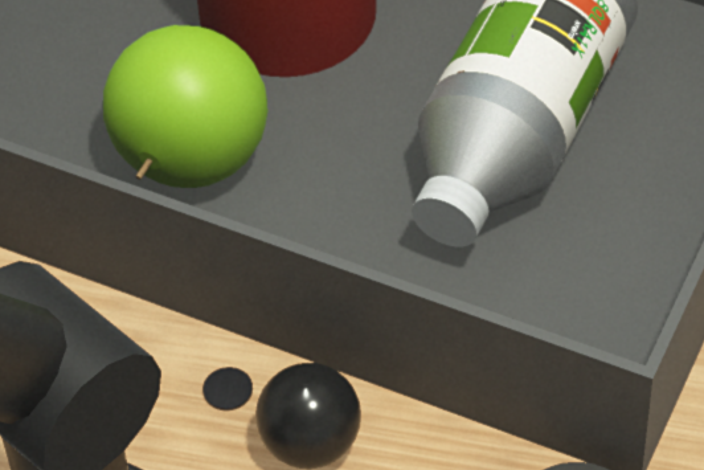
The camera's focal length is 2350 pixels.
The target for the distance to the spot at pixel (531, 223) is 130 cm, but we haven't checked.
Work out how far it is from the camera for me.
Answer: approximately 103.2 cm
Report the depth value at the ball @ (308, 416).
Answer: approximately 93.2 cm
